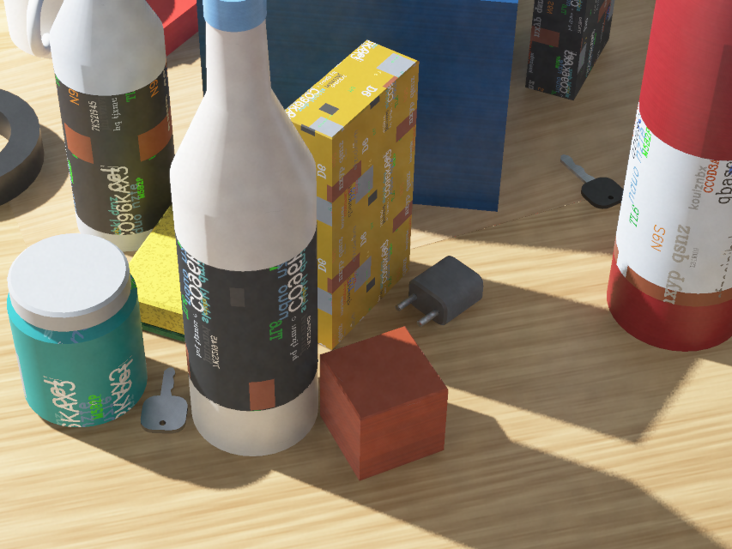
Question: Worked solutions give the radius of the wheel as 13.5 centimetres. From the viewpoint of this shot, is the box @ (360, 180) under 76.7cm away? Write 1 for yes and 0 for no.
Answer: 0

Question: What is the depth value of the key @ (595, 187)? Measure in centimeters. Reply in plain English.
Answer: Depth: 109.9cm.

